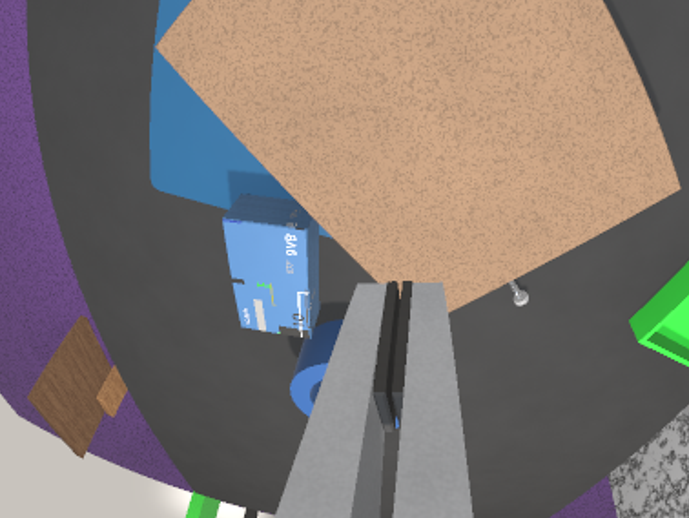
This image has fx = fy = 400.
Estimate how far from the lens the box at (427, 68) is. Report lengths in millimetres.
I'd say 164 mm.
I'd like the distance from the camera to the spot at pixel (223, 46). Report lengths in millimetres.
Looks like 174 mm.
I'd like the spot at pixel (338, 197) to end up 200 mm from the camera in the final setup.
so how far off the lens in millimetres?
That's 213 mm.
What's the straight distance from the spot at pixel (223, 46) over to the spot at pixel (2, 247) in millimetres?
2746 mm or so.
